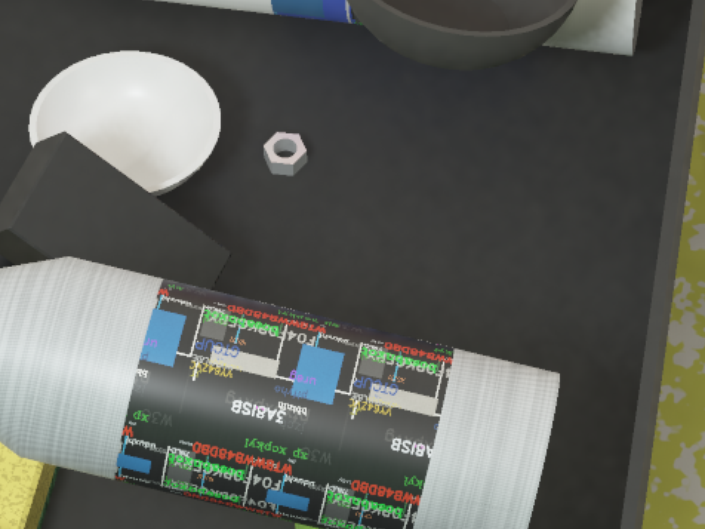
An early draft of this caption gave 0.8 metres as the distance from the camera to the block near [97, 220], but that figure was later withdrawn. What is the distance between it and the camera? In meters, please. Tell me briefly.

The depth at the block near [97, 220] is 1.6 metres.

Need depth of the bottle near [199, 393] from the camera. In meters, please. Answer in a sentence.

The z-distance from the camera to the bottle near [199, 393] is 1.4 metres.

